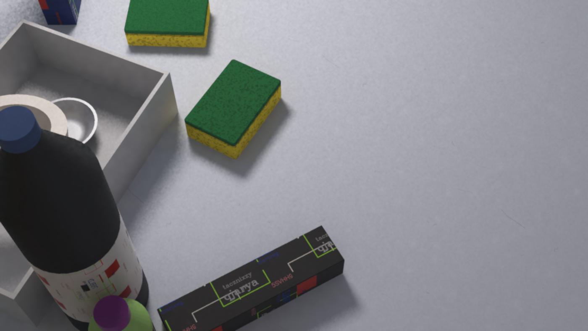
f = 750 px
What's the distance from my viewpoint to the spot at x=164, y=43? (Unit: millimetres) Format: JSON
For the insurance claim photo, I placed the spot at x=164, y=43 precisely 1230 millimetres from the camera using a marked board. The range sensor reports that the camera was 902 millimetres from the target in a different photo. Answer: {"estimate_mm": 1230}
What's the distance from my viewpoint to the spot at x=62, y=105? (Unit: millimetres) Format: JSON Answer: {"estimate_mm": 1143}
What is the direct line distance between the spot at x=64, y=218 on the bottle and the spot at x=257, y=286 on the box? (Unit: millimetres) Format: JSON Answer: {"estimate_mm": 316}
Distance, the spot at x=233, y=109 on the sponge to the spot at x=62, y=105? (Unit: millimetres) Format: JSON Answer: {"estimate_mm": 265}
